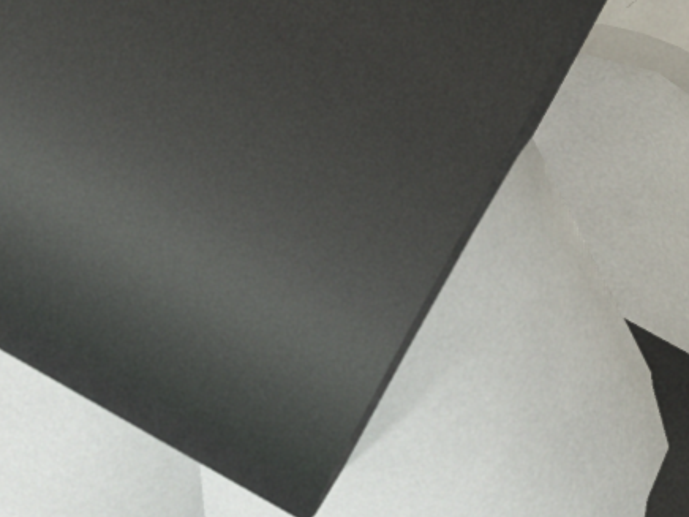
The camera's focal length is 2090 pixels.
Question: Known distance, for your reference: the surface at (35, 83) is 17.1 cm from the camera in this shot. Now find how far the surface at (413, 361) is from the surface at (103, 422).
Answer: 3.2 cm

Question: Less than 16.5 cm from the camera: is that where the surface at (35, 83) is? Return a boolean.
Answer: false

